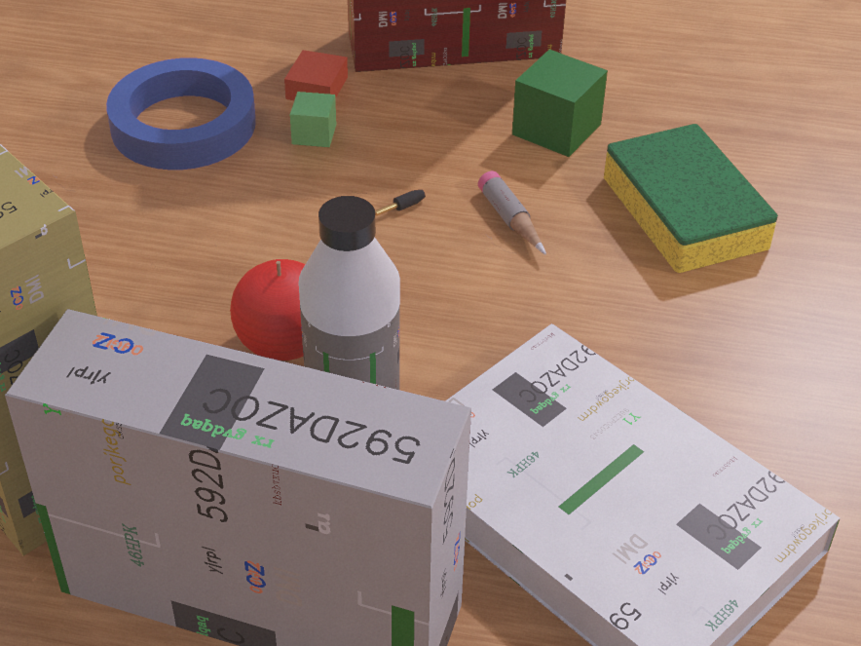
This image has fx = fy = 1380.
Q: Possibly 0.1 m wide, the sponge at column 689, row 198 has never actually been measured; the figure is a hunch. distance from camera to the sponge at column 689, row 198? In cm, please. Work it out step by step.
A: Actual size ≈ 7.9 cm
Edge pixels: (644, 230), (732, 163)
Size in pixels = √((732 − 644)² + (230 − 163)²) = 111 px
Distance = focal length × actual size ÷ size in pixels = 1380 × 7.9 ÷ 111 = 98.2 cm
